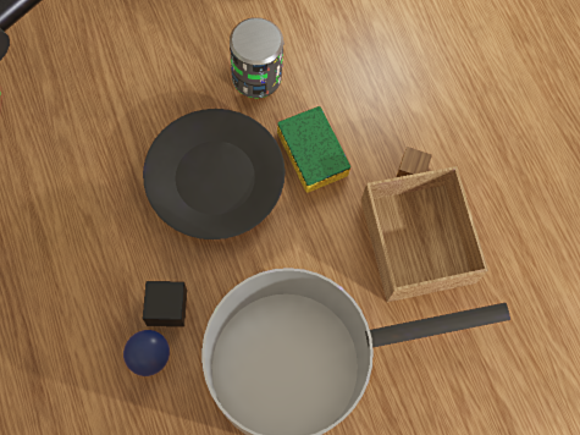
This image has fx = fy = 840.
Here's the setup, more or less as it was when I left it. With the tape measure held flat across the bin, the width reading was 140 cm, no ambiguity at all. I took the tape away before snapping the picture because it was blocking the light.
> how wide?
That 140 cm doesn't fit this picture. I'd estimate 140 millimetres.
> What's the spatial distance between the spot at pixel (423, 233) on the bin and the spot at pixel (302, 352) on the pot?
approximately 235 millimetres
